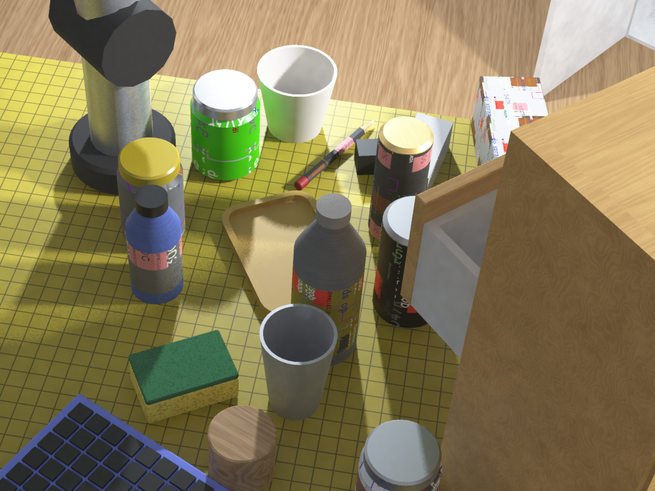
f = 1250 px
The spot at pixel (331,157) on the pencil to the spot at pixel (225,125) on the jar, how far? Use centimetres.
Around 13.8 centimeters.
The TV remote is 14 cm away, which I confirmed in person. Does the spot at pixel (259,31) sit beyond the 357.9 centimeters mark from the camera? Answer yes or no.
No.
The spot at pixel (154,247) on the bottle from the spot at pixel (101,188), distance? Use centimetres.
Around 17.7 centimeters.
